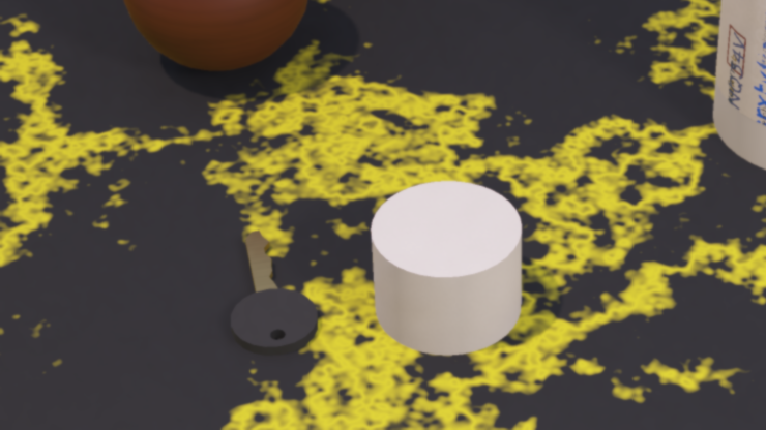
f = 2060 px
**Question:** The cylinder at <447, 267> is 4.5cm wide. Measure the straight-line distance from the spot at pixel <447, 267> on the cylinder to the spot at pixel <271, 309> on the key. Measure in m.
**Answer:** Straight line: 0.064 m.

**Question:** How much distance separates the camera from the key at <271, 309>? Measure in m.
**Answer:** 0.646 m from the camera.

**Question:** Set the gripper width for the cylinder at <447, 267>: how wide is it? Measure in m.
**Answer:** It's 0.045 m, as stated.

